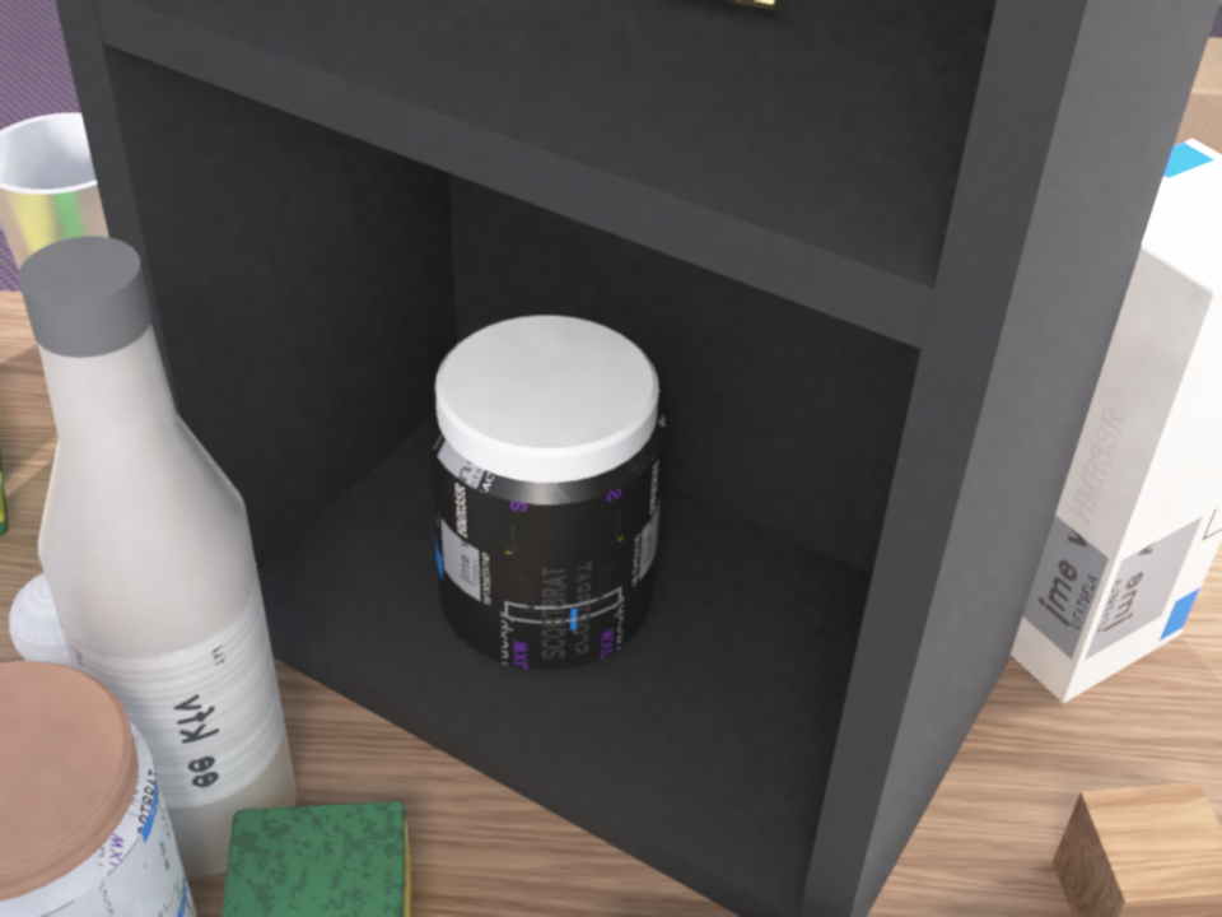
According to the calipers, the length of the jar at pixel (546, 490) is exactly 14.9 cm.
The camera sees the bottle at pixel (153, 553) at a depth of 47.8 cm.
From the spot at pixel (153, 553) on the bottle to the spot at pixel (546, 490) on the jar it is 15.6 cm.
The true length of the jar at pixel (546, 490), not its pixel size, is 14.9 cm.
